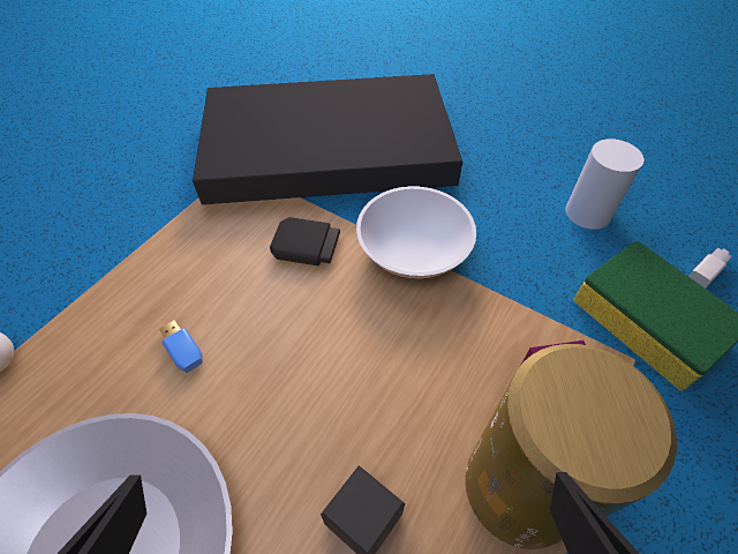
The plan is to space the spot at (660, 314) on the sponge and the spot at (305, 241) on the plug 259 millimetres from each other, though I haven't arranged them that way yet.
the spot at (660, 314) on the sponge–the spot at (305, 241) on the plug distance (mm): 262
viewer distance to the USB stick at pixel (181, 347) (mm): 339
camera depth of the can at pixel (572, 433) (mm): 191
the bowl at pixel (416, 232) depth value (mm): 410
